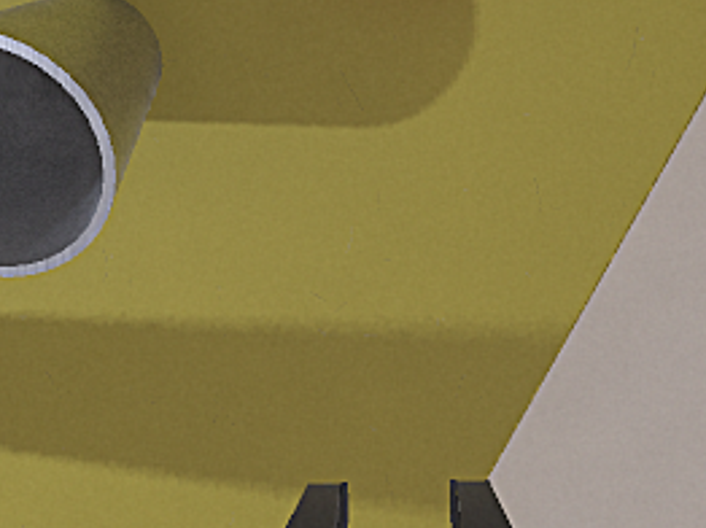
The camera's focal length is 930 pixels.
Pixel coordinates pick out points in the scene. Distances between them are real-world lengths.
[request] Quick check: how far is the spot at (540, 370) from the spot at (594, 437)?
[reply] Approx. 36.7 inches.
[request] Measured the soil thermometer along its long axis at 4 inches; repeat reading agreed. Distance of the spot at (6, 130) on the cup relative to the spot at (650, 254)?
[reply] Approx. 37.8 inches.
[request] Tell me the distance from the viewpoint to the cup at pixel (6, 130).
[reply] Approx. 11.8 inches.
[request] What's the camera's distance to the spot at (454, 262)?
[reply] Approx. 14.2 inches.
